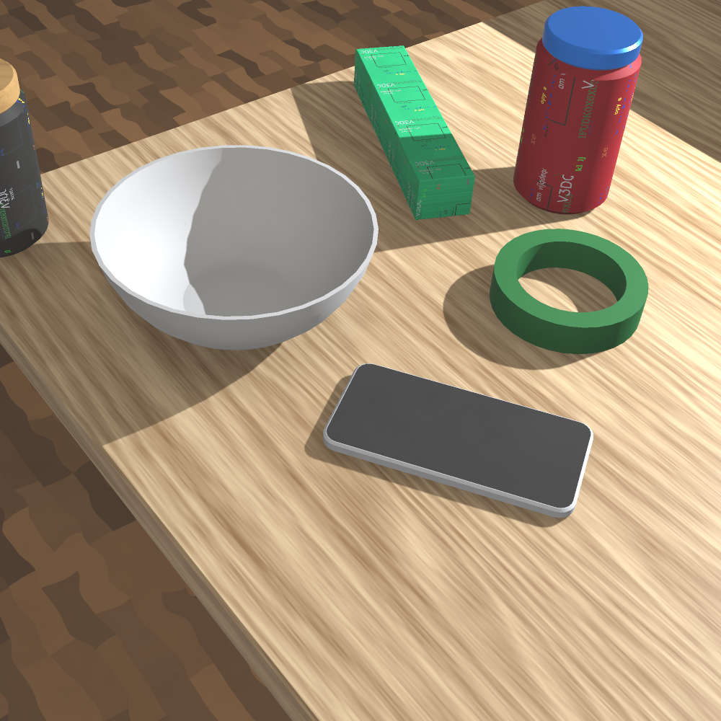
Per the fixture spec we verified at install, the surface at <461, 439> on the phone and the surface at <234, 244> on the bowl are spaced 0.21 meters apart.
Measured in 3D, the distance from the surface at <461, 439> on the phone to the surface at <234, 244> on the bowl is 0.21 meters.
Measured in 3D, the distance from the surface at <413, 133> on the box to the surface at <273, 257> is 0.15 meters.
